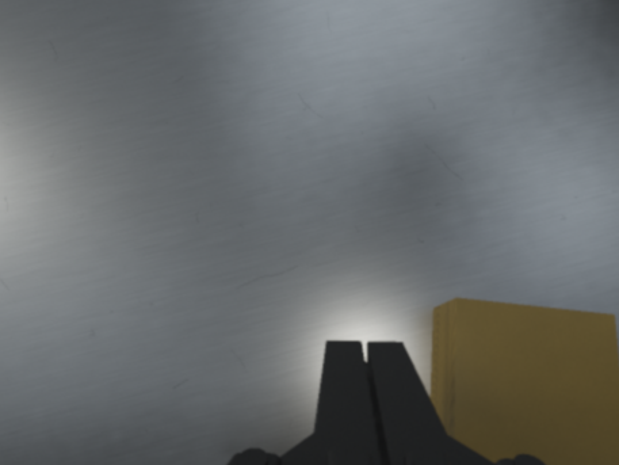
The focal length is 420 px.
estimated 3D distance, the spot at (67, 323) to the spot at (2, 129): 90 mm
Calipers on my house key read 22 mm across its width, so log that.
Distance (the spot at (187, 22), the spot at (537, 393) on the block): 193 mm
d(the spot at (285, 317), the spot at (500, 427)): 73 mm
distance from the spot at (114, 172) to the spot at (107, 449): 99 mm
